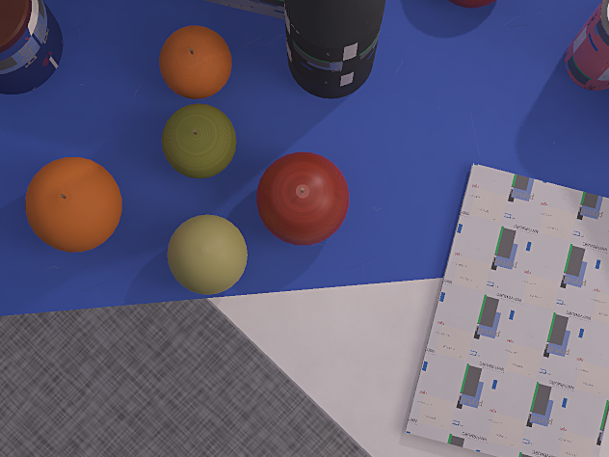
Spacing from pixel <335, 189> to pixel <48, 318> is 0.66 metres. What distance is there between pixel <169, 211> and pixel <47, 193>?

0.093 metres.

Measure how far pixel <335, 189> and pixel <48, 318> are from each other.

0.66 metres.

